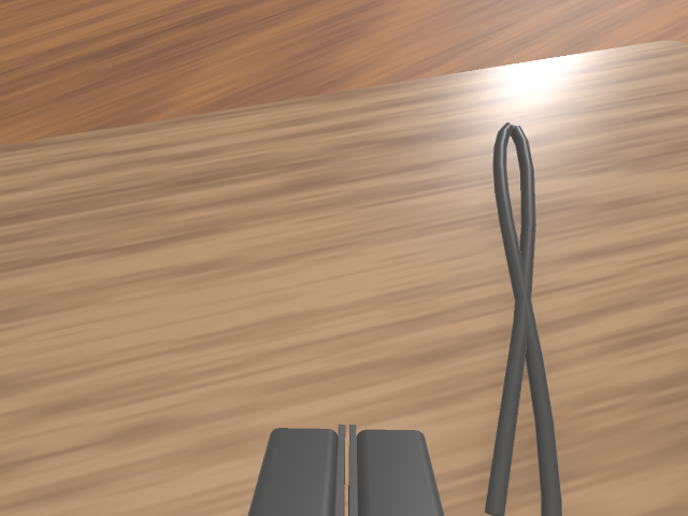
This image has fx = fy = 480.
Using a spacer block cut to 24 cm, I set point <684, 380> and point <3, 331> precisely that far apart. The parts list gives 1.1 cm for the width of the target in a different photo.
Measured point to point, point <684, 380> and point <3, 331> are 24 cm apart.
